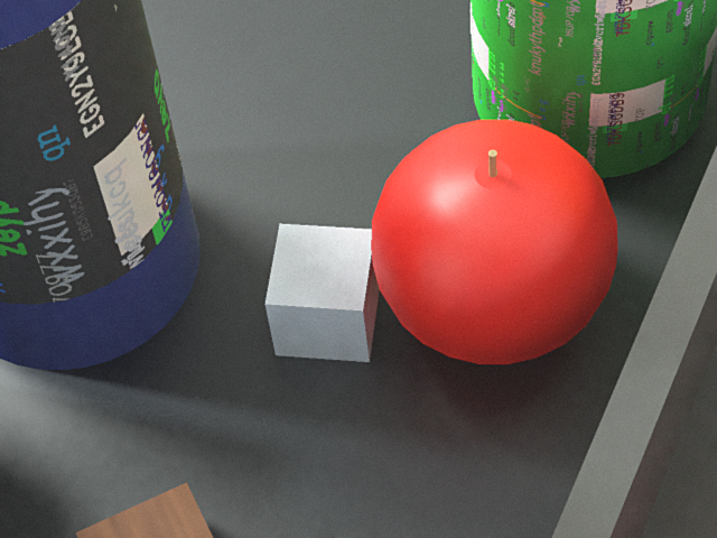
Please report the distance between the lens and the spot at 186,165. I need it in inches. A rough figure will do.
25 in
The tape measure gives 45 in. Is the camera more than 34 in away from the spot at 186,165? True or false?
true
